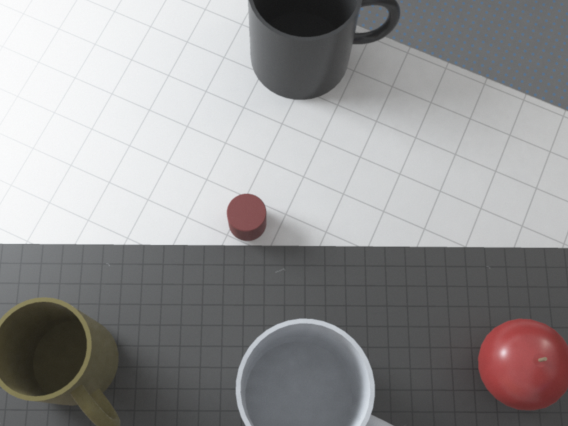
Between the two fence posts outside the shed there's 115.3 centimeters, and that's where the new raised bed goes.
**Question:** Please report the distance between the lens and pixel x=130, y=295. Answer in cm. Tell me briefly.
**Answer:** Pixel x=130, y=295 has a depth from the camera of 57.9 centimeters.

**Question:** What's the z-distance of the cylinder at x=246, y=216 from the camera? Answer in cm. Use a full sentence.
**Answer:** The cylinder at x=246, y=216 has a depth from the camera of 56.9 centimeters.

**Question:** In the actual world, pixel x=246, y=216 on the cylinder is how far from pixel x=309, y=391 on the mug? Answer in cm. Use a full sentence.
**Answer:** In the real scene, pixel x=246, y=216 on the cylinder and pixel x=309, y=391 on the mug are separated by 14.7 centimeters, point to point.

